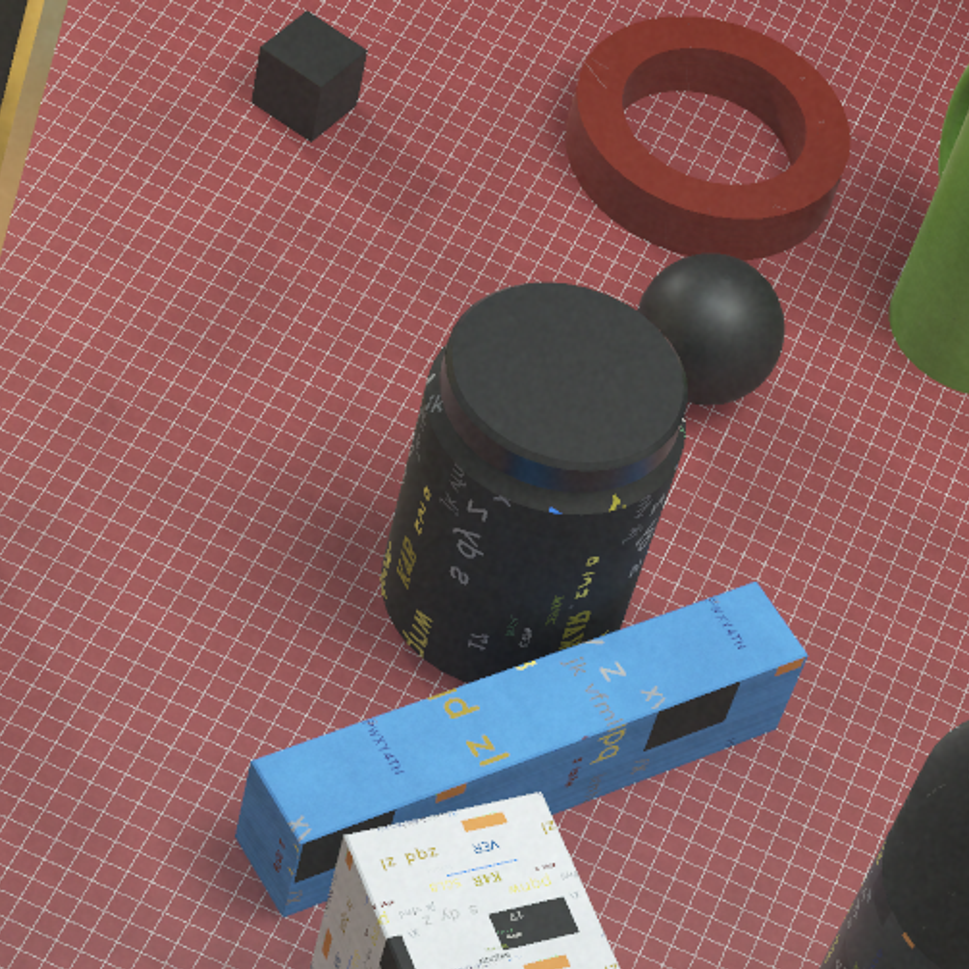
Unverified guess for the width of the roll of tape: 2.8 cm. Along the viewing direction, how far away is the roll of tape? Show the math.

True size ≈ 11.0 cm
Opposite edges: (575, 95), (838, 182)
Size in the image = √((838 - 575)² + (182 - 95)²) = 277 px
Focal length ≈ 3160 px
Distance from the camera = focal length · true size / size in the image = 3160 · 11.0 / 277 = 125.5 cm
